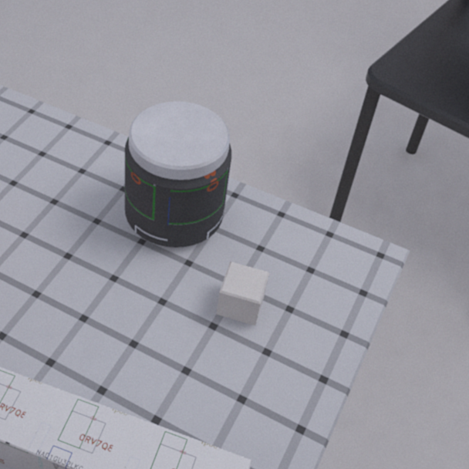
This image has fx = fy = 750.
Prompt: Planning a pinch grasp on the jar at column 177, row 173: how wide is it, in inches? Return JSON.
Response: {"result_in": 3.4}

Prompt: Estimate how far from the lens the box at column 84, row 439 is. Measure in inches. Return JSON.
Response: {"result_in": 19.3}

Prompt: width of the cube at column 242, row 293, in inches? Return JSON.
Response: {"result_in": 1.3}

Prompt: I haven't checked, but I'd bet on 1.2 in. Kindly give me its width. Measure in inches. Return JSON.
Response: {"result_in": 1.3}

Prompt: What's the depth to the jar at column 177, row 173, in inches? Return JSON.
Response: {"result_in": 23.1}

